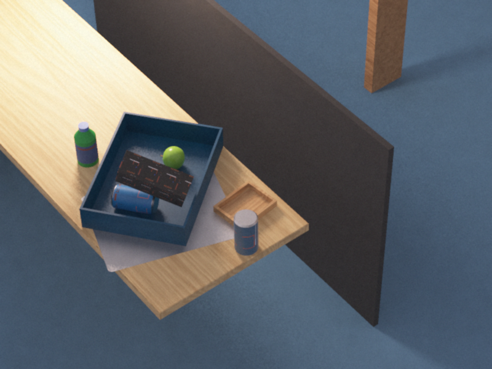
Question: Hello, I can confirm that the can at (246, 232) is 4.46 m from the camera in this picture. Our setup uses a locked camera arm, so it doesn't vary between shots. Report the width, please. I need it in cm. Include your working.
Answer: Depth = 446.0 cm (your figure)
Edges: (233, 233), (257, 232)
Span in pixels = √((257 - 233)² + (233 - 232)²) = 24 px
Focal length ≈ 1370 px
Actual span = depth · span in pixels / focal length = 446.0 · 24 / 1370 = 7.8 cm
